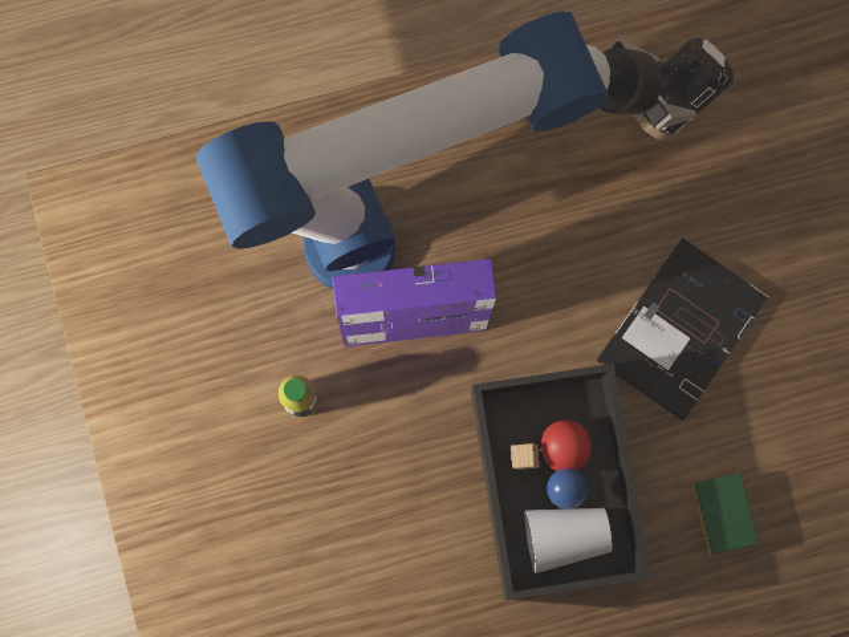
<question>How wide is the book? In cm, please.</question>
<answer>Somewhere near 15 cm.</answer>
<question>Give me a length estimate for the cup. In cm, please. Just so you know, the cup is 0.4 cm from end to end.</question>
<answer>It looks closer to 12 cm, so I'd double-check that 0.4 cm.</answer>
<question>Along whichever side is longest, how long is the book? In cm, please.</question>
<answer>I'd say 22 cm.</answer>
